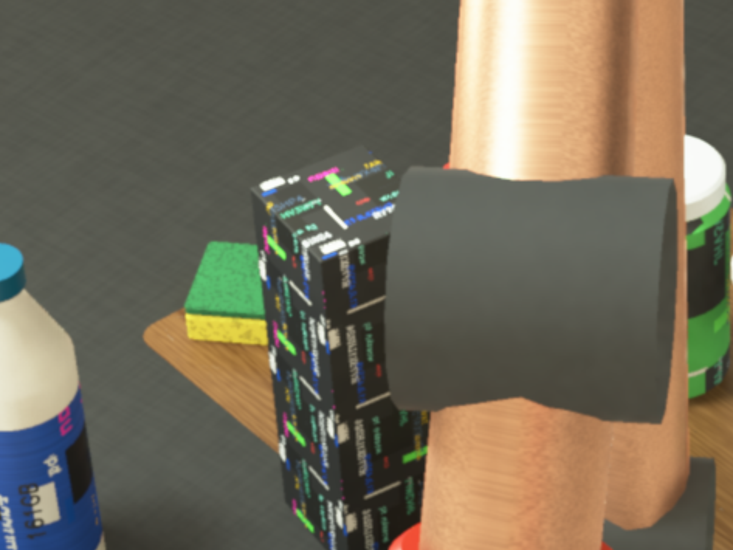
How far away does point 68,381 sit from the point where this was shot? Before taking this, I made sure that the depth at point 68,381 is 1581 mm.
1581 mm
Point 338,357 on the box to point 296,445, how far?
Approx. 100 mm
